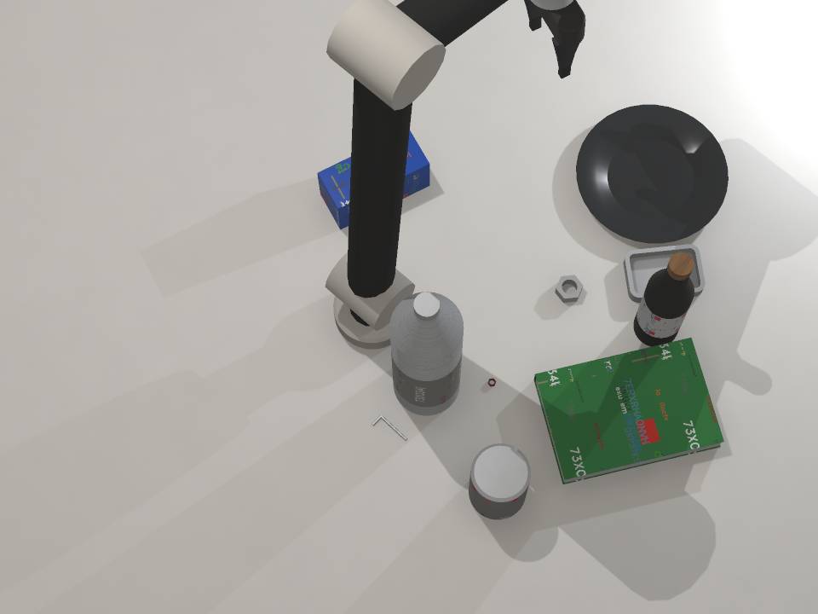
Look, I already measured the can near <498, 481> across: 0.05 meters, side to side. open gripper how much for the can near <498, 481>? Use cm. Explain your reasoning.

Actual size ≈ 5.0 cm (your figure)
So the width is 5.0 cm.
